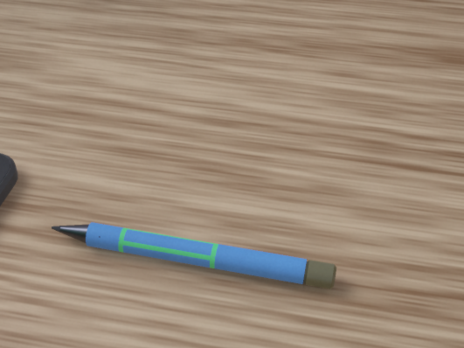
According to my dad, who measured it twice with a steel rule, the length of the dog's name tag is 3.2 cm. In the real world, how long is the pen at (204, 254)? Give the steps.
Distance from the camera ~ 27.3 cm
Edge pixels: (51, 227), (335, 277)
Size in the image = sqrt((335 - 51)**2 + (277 - 227)**2) = 288 px
Focal length ~ 740 px
Physical size = distance from the camera * size in the image / focal length = 27.3 * 288 / 740 = 10.6 cm
